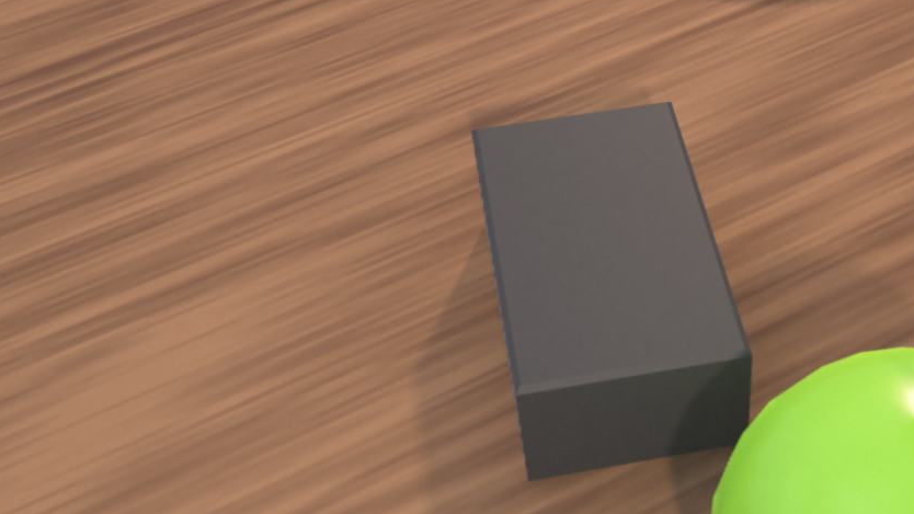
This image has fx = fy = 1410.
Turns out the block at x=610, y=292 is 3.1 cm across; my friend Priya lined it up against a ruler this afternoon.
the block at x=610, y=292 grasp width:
3.1 cm
